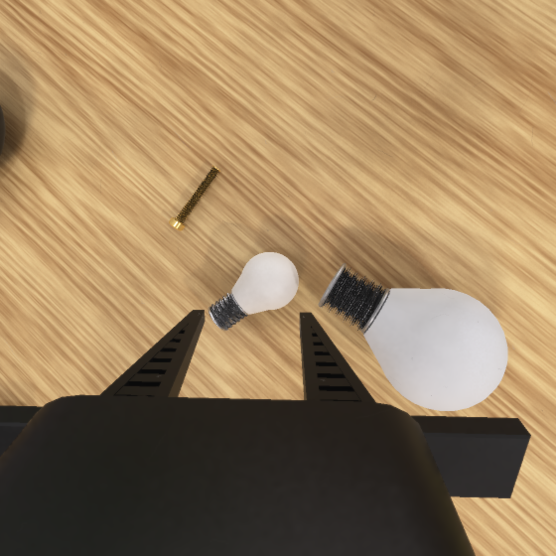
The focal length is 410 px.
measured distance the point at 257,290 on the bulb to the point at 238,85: 12 cm.
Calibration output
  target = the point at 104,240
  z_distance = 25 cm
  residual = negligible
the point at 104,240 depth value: 25 cm.
